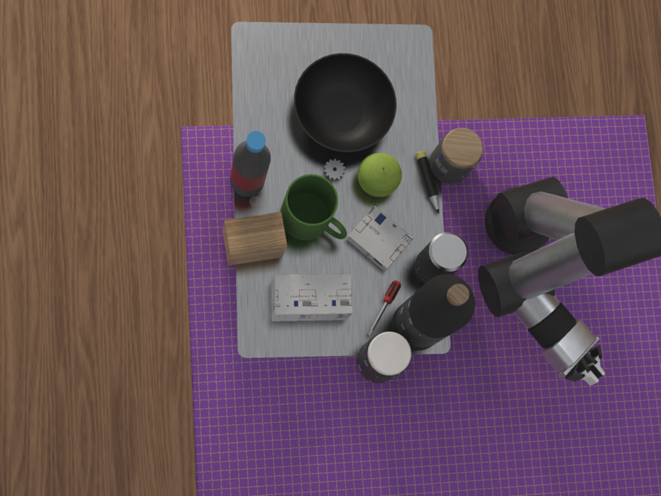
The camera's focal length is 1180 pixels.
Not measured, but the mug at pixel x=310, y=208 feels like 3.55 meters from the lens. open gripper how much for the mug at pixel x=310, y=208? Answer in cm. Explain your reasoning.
Depth ≈ 196.8 cm
Endpoints: (282, 217), (337, 203)
Span in the image = √((337 - 282)² + (217 - 203)²) = 57 px
Real span = depth × span in the image / focal length = 196.8 × 57 / 1180 = 9.5 cm
